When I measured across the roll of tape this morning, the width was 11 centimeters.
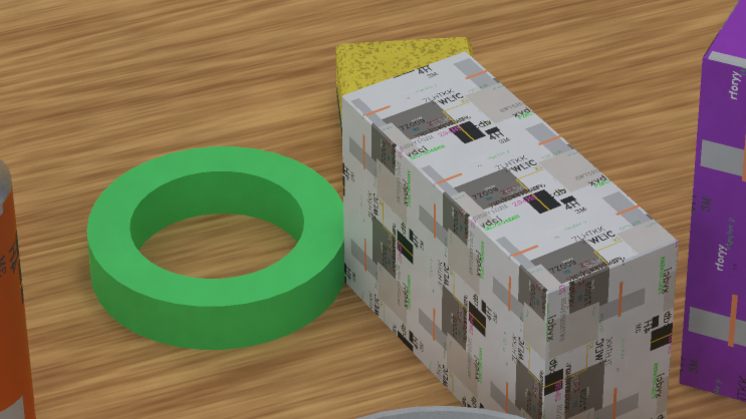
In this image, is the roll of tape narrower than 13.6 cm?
Yes

